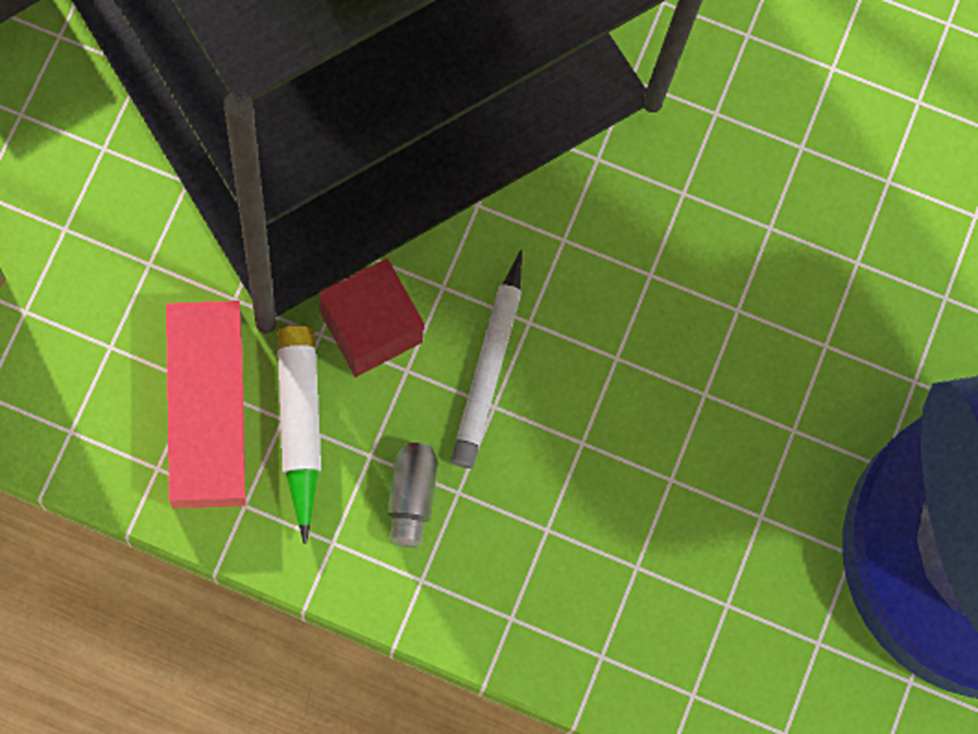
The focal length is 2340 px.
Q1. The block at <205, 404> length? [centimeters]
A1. 10 cm

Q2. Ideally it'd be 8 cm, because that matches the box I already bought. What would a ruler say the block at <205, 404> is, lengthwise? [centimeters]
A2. 10 cm

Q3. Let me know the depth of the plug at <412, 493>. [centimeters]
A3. 111.7 cm

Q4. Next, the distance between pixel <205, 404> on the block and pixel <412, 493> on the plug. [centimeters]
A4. 10.8 cm

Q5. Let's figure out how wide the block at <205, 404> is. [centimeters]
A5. 3.6 cm

